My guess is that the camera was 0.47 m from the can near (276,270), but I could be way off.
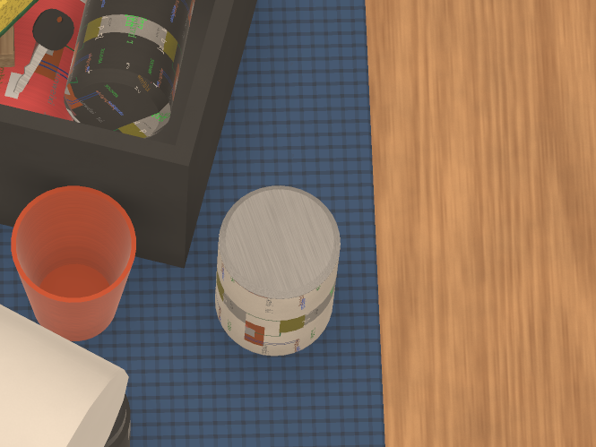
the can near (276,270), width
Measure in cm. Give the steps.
Distance from the camera ≈ 279.7 cm
Edges: (216, 264), (335, 277)
Size in the image = √((335 − 216)² + (277 − 264)²) = 120 px
Focal length ≈ 4600 px
True size = distance from the camera × size in the image ÷ focal length = 279.7 × 120 ÷ 4600 = 7.3 cm
